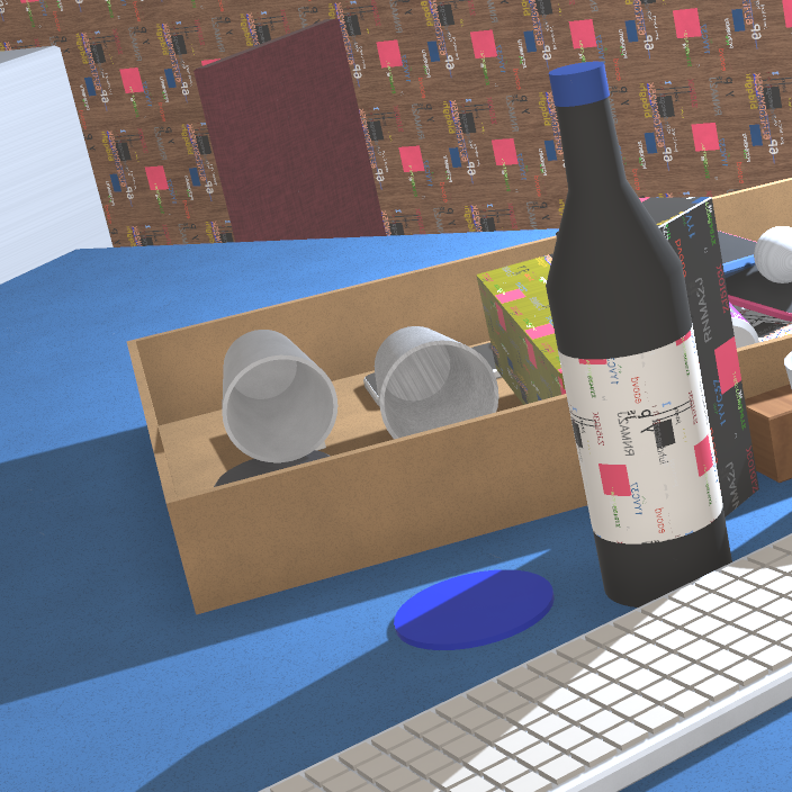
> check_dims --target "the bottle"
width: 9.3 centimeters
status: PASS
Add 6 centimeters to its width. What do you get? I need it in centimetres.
Going by the figure you gave, it's 15.3 centimeters.
